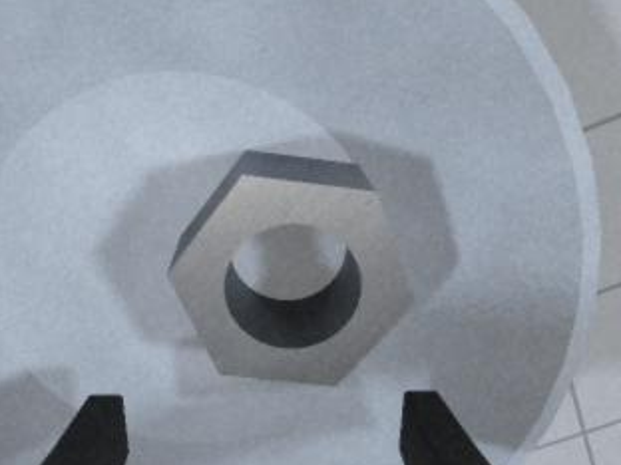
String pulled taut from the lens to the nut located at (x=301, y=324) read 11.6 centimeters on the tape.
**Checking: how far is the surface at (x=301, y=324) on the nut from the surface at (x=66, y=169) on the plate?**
5.6 centimeters

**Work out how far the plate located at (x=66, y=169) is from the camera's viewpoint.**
11.4 centimeters

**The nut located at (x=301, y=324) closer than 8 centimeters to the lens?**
no

